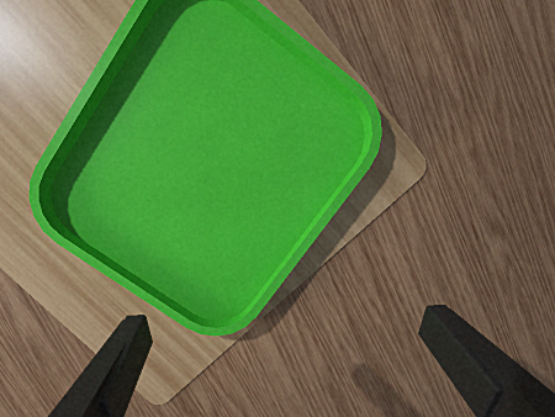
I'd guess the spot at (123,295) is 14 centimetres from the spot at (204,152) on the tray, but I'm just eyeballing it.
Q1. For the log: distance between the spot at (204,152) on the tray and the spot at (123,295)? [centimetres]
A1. Roughly 12.5 centimetres

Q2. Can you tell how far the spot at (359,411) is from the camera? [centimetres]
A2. Roughly 23.4 centimetres

